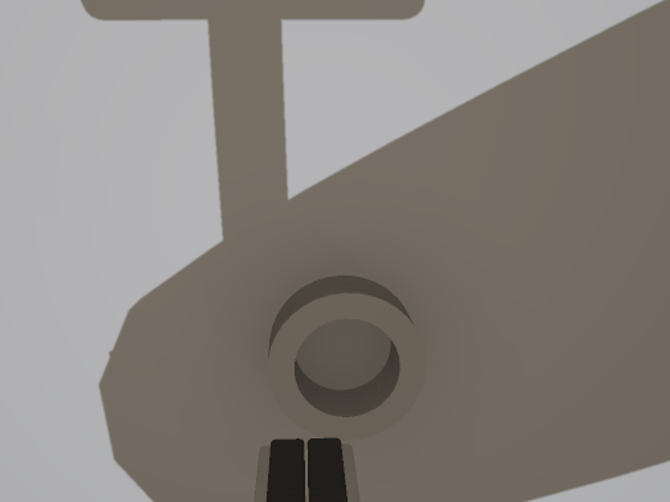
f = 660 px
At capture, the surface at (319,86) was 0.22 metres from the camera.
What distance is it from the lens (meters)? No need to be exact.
0.22 metres
